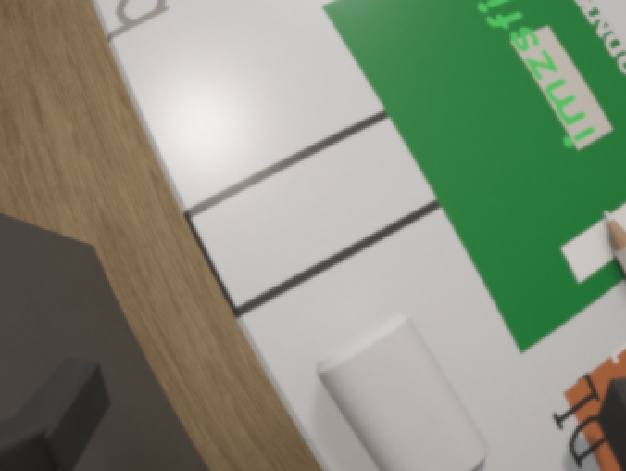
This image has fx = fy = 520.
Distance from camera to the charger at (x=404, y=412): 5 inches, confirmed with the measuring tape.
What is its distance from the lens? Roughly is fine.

5 inches.

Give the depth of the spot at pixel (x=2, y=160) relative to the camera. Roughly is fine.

~35 inches.

